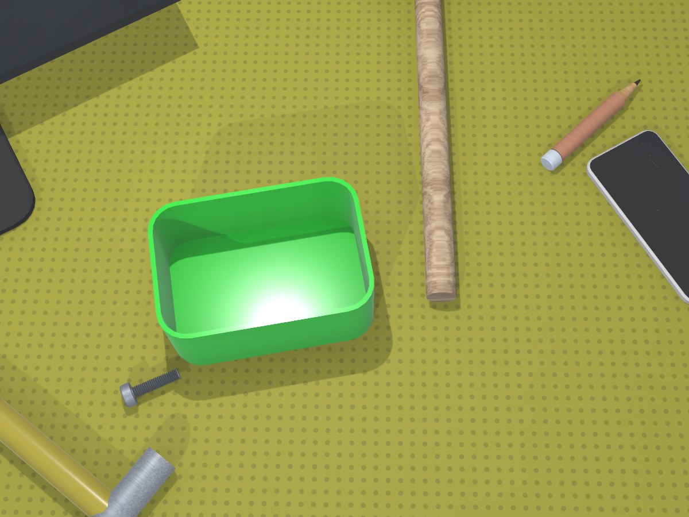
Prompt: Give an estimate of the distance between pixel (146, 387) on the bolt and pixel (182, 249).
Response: 5 in

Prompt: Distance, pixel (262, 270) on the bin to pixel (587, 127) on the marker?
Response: 12.3 in

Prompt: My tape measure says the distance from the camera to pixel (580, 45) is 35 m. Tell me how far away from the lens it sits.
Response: It looks closer to 35 in, so I'd double-check that 35 m.

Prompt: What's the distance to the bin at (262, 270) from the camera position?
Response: 31.7 in

